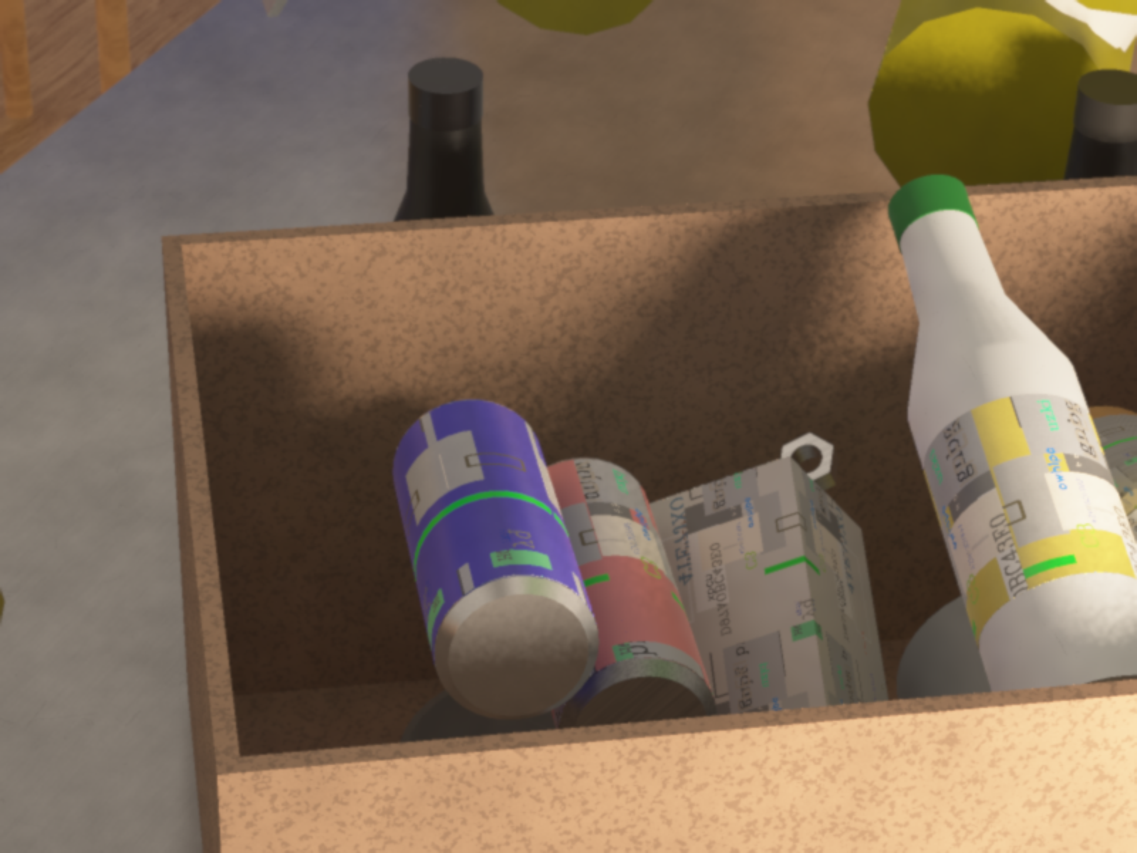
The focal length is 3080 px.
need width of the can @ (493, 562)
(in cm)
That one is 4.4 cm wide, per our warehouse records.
4.4 cm
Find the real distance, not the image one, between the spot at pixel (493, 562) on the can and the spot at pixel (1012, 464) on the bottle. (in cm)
15.3 cm
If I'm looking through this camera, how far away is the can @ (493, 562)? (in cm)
83.4 cm
